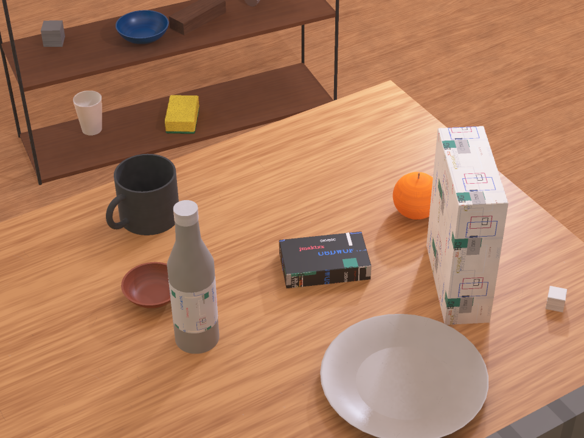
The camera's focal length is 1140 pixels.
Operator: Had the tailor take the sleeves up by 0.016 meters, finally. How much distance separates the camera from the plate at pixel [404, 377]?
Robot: approximately 1.48 meters
